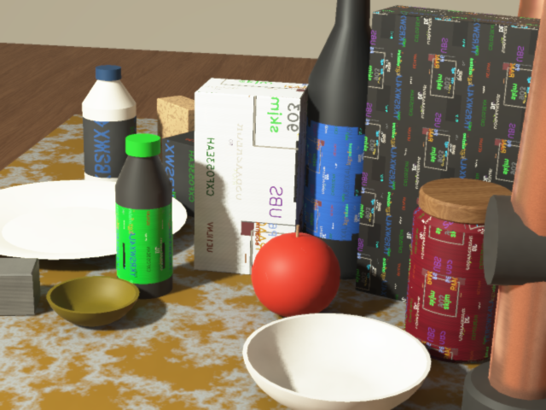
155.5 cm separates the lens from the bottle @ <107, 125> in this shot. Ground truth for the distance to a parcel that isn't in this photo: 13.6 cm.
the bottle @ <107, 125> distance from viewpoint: 155.5 cm
